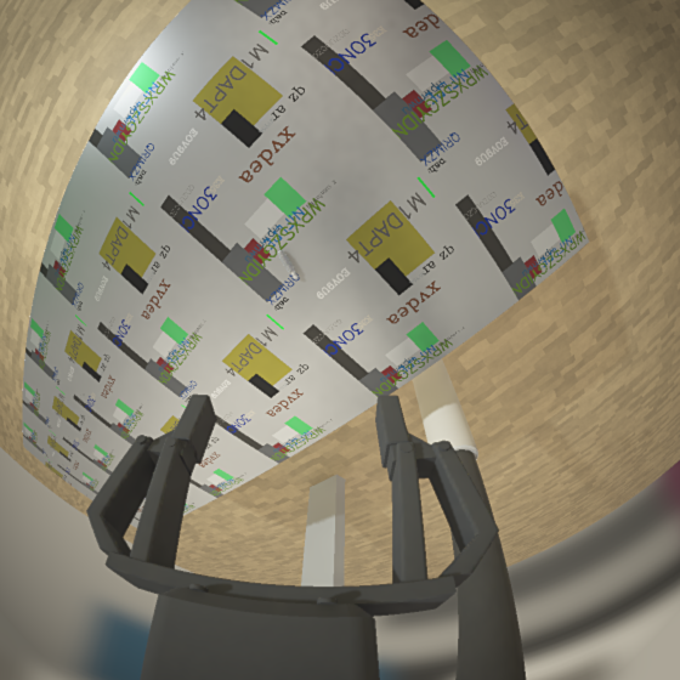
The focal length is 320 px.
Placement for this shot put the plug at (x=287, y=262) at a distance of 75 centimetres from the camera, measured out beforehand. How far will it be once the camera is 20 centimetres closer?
55 centimetres
